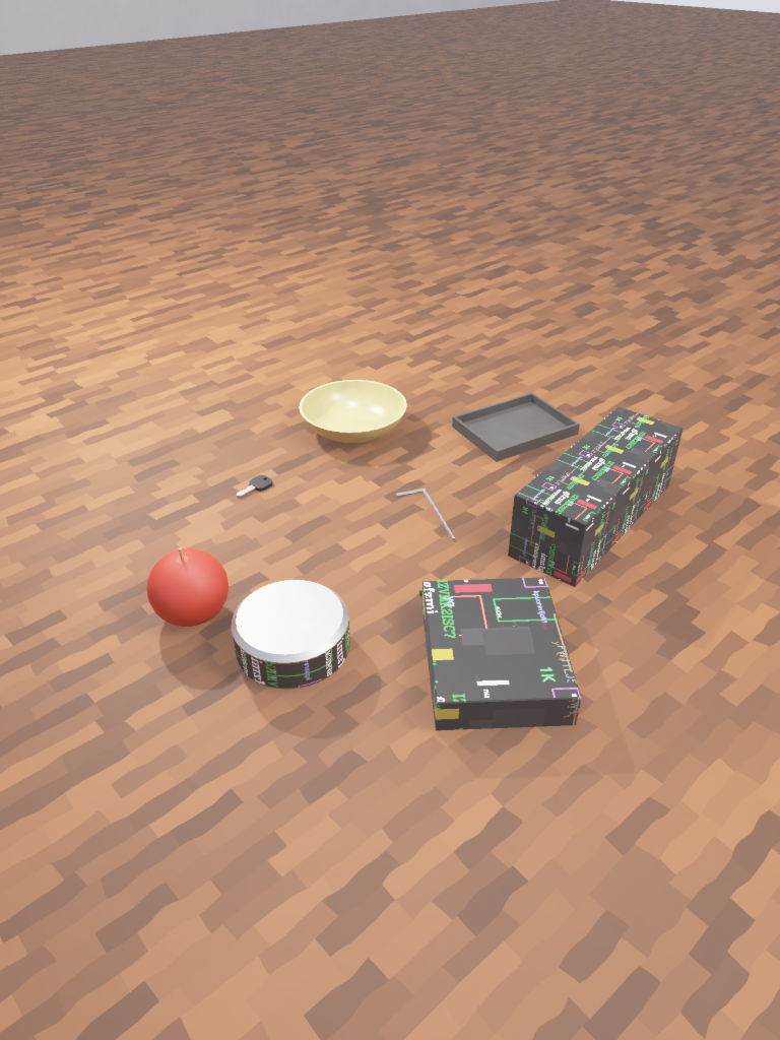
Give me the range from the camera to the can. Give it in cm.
56.6 cm
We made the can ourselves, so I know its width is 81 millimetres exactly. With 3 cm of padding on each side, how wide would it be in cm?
14.1 cm
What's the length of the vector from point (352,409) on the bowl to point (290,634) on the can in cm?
37.2 cm
